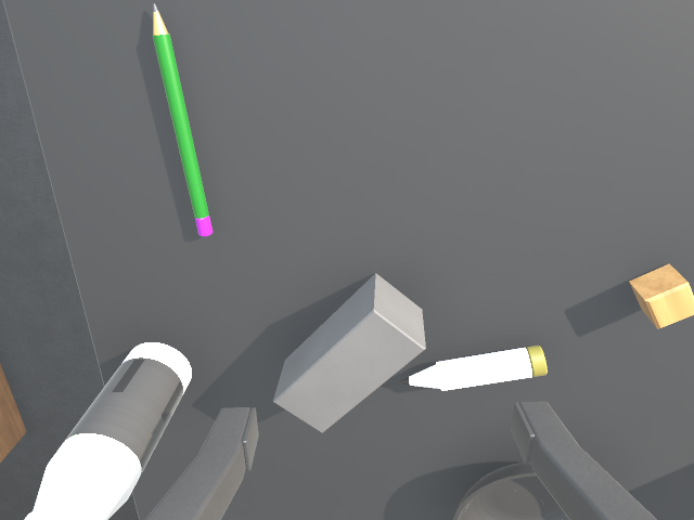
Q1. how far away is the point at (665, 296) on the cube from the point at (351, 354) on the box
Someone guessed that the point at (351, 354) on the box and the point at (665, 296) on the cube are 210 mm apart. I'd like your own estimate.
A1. About 162 mm.

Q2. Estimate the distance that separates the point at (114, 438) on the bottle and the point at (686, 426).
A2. About 343 mm.

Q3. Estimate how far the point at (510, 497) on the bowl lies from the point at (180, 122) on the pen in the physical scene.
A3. About 330 mm.

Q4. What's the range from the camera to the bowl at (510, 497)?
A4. About 348 mm.

